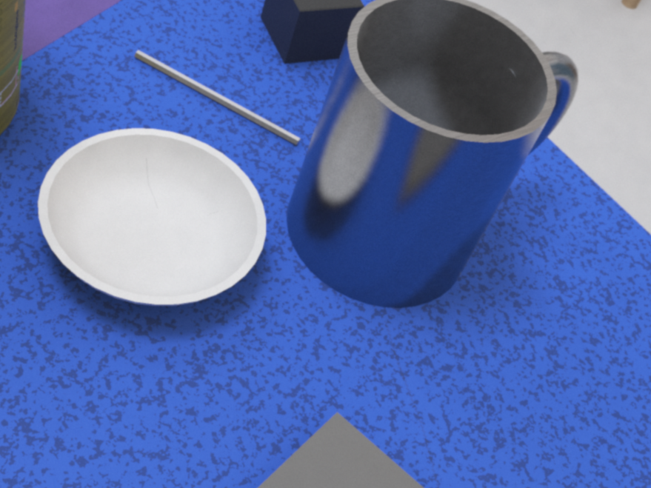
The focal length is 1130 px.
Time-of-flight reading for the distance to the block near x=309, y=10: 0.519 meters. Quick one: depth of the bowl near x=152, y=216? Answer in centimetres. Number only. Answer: 45.7
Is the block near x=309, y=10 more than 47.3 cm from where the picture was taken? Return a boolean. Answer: True
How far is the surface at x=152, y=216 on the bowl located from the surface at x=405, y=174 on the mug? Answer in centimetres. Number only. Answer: 11.3
